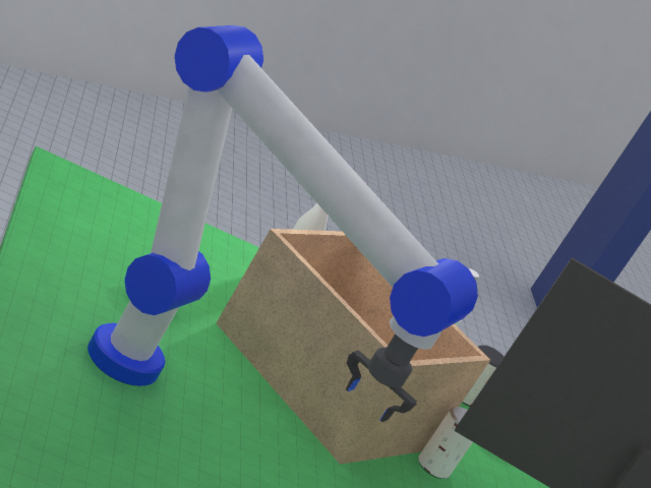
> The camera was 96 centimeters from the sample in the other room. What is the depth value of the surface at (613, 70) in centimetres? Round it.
~689 centimeters
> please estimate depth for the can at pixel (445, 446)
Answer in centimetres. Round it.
~262 centimeters
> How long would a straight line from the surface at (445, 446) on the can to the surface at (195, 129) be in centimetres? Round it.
~76 centimeters
